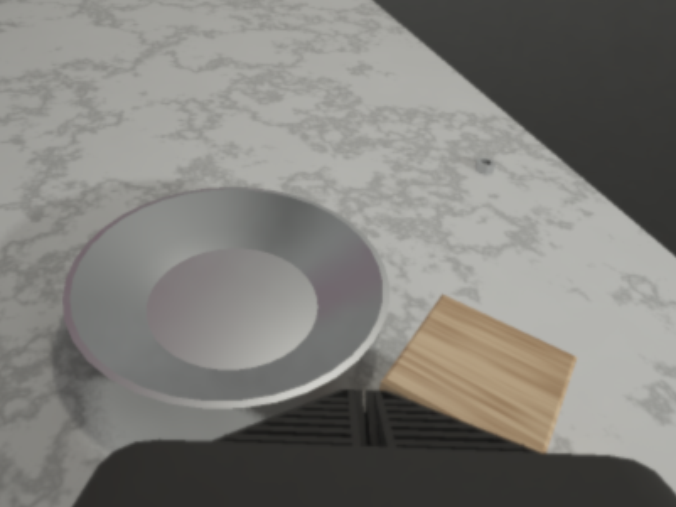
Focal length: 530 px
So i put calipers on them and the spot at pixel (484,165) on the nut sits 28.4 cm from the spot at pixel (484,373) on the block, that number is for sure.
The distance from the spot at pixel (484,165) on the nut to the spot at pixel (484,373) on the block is 28.4 cm.
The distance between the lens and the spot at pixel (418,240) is 38.2 cm.
